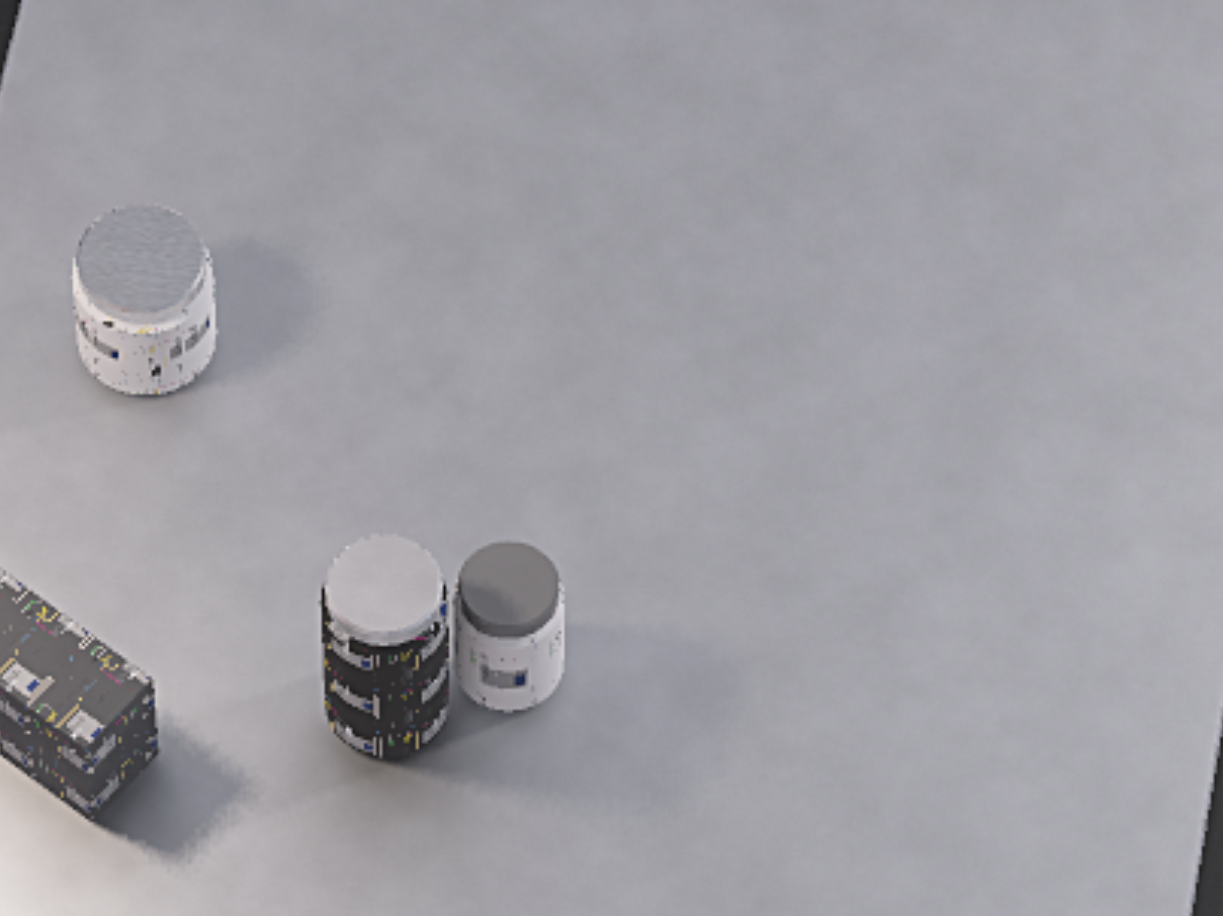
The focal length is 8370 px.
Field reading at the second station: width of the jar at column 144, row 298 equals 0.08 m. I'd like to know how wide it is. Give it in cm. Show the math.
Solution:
Physical size ≈ 8.0 cm (given)
There's nothing to calculate: the width is 8.0 cm.
